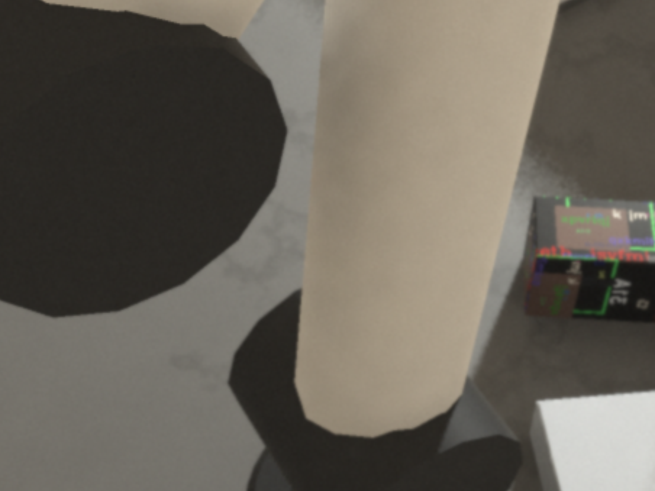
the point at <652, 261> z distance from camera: 21.8 inches
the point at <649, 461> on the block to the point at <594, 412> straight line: 1.2 inches
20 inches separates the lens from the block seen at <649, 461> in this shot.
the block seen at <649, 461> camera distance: 20 inches
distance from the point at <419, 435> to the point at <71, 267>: 6.5 inches
